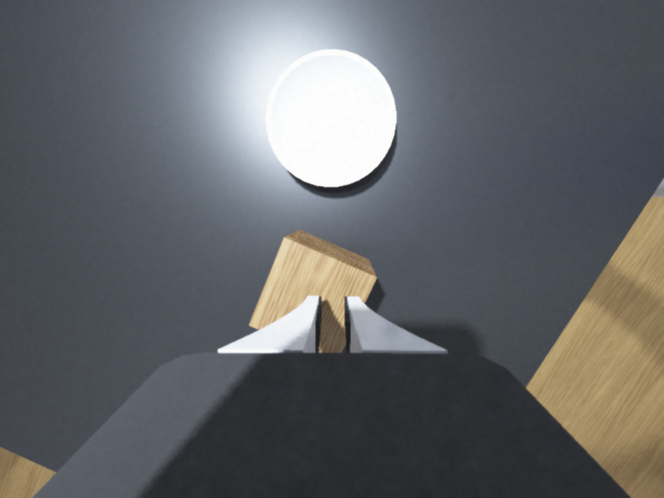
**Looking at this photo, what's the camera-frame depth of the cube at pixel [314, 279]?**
Along the camera's viewing axis, the cube at pixel [314, 279] is 6.3 inches out.

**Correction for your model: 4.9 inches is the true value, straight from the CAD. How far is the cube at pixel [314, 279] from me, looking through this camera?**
The range from the camera to the cube at pixel [314, 279] is 4.9 inches.

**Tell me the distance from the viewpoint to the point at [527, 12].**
The range from the camera to the point at [527, 12] is 5.7 inches.

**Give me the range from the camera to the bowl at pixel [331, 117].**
The distance from the camera to the bowl at pixel [331, 117] is 6 inches.

